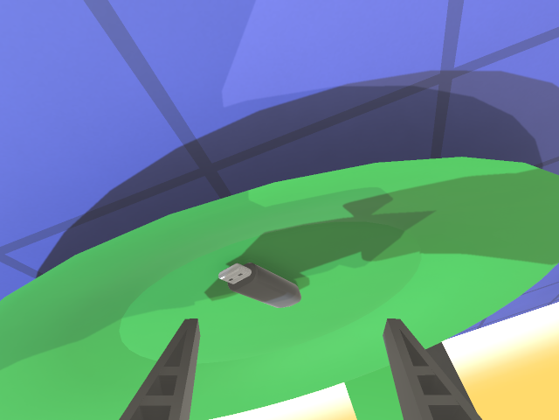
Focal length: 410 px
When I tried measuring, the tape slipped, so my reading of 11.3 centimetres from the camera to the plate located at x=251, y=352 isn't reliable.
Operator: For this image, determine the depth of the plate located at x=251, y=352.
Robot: 21.5 centimetres
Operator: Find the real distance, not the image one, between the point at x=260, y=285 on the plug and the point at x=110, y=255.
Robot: 6.2 centimetres
